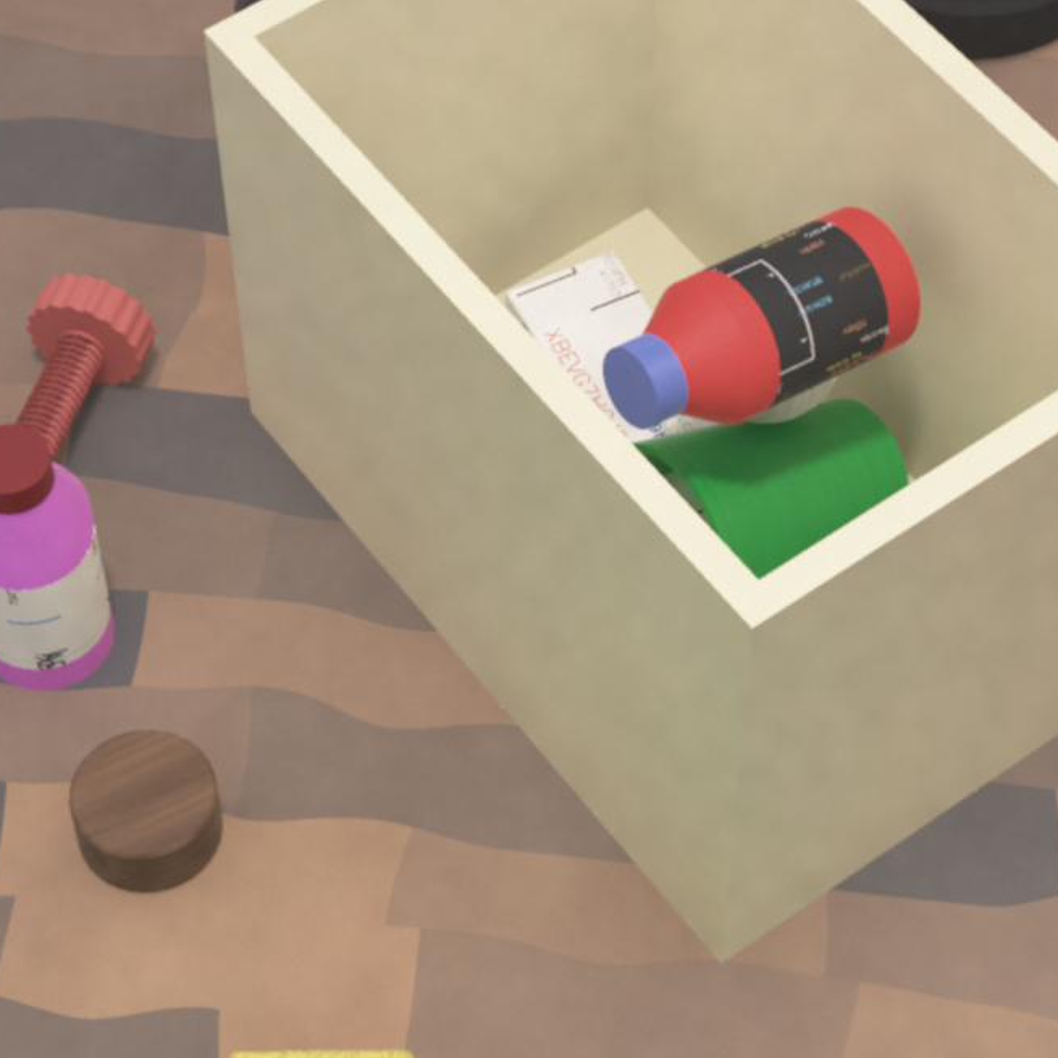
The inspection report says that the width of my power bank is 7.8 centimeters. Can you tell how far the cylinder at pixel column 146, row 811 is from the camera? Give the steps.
Real size ≈ 5.2 cm
Endpoints: (75, 825), (219, 796)
Size in the image = √((219 - 75)² + (825 - 796)²) = 147 px
Focal length ≈ 3320 px
Distance from the camera = focal length × real size / size in the image = 3320 × 5.2 / 147 = 117.4 cm
